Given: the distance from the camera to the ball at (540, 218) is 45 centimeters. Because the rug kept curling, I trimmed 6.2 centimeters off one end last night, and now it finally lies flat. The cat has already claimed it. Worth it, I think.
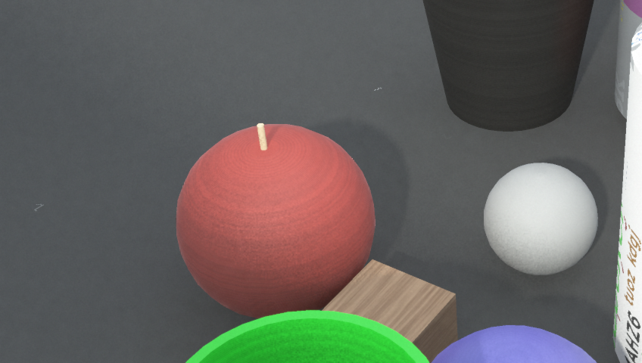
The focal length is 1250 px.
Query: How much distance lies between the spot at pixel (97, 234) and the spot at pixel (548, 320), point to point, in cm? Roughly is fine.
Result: 19 centimeters
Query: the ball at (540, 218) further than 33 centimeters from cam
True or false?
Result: true
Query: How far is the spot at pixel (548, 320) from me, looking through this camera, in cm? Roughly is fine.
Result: 46 centimeters
